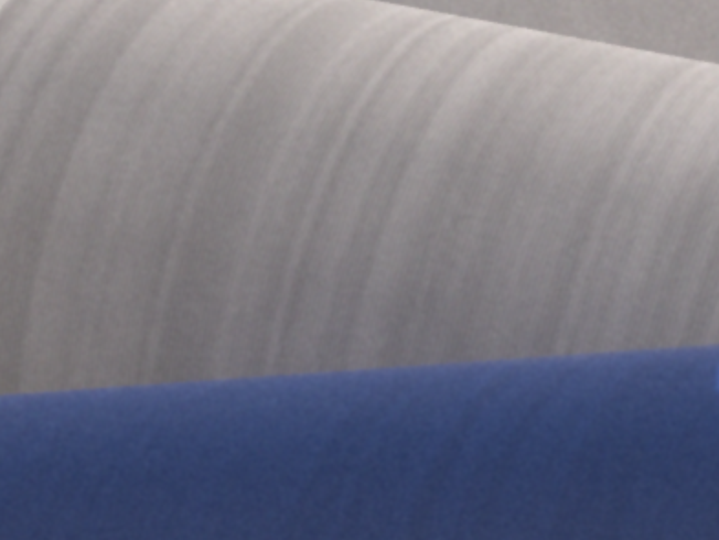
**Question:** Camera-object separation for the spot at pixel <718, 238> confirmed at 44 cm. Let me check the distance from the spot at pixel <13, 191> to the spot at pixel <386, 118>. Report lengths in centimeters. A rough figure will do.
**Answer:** 6 cm

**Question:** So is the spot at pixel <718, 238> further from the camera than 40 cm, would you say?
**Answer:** Yes

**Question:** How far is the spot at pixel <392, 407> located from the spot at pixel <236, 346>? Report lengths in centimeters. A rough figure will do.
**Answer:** 12 cm

